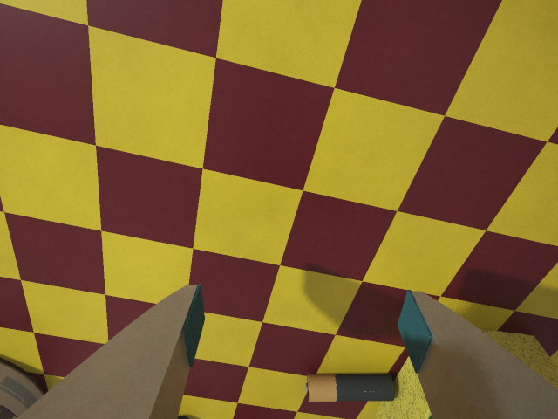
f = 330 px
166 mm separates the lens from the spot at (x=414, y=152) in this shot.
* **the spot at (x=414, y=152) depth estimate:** 166 mm
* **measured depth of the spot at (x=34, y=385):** 272 mm
